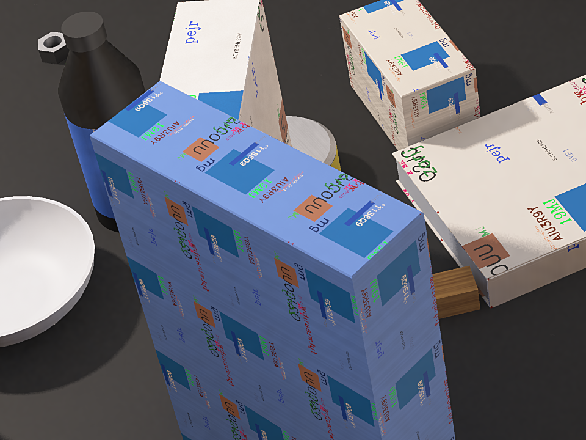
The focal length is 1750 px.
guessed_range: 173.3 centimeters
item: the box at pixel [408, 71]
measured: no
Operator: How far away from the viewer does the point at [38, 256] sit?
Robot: 132.3 centimeters
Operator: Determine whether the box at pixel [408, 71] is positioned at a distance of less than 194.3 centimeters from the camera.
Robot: Yes
